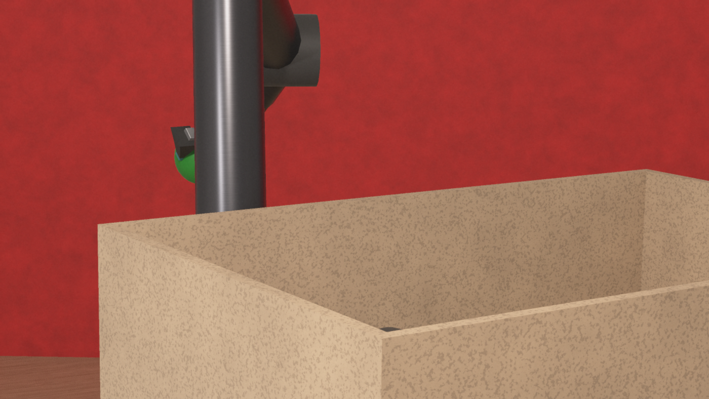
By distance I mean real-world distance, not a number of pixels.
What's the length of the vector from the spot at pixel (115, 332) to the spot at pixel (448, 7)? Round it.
Approximately 3.15 meters.
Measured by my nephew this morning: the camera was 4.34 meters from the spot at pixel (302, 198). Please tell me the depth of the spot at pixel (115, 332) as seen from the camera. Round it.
Approximately 1.19 meters.
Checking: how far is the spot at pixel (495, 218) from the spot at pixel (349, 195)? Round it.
Approximately 2.93 meters.
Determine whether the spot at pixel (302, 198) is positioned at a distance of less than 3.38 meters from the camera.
No.
